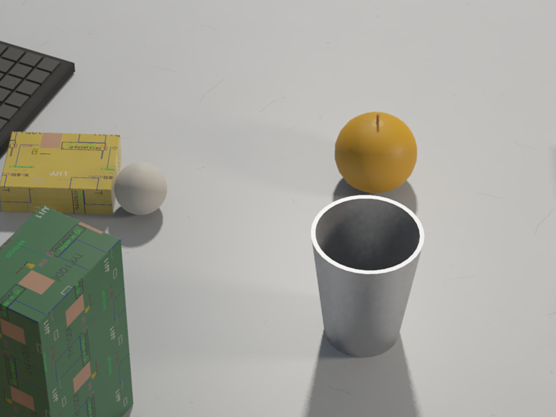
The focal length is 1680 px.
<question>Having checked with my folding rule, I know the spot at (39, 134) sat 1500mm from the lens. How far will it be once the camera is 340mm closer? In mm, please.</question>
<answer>1160</answer>
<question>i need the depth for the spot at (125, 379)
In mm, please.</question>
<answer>1281</answer>
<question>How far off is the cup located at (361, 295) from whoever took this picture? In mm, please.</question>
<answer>1286</answer>
